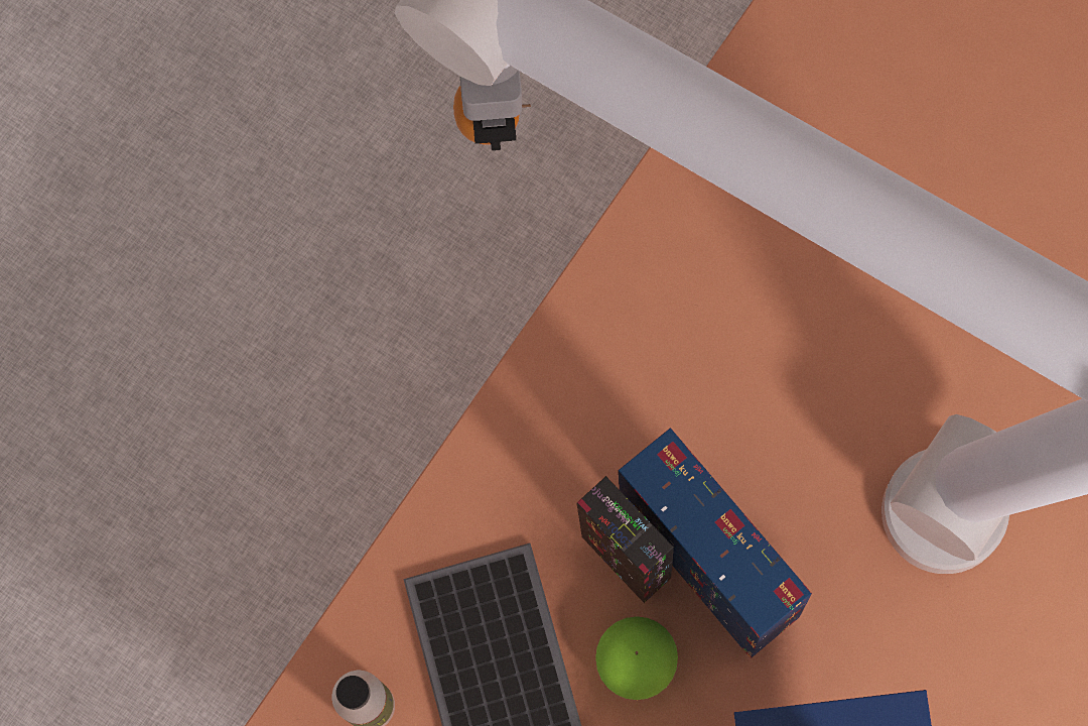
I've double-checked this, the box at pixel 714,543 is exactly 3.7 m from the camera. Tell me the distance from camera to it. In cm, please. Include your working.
Distance from the camera = 370.0 cm (given)
So the depth is 370.0 cm.
